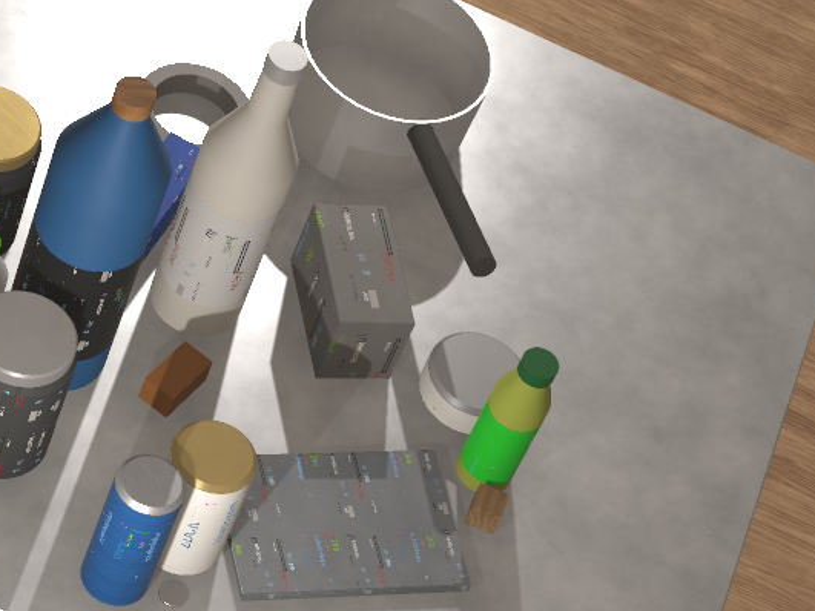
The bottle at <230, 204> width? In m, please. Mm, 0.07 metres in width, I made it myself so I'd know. 0.07 metres.
